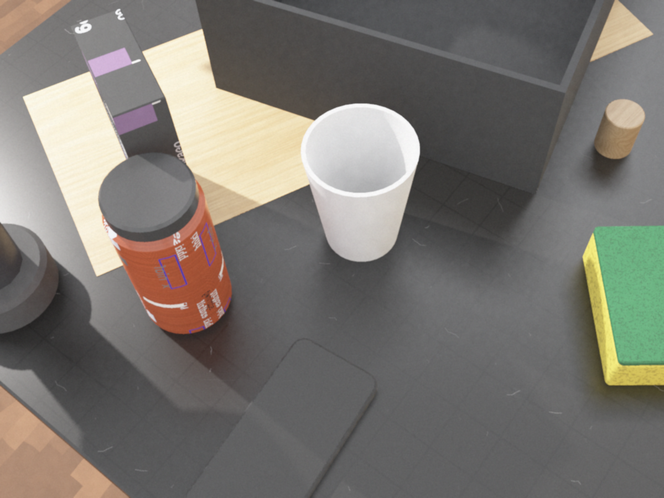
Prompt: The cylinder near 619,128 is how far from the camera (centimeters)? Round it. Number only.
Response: 65

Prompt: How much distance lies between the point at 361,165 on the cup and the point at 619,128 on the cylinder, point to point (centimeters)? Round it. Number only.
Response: 21

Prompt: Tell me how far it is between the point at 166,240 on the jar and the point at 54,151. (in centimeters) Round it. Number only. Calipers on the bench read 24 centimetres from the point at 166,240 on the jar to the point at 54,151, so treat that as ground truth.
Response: 24

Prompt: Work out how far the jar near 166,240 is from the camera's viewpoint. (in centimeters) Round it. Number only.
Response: 47

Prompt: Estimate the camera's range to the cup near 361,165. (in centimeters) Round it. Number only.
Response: 58

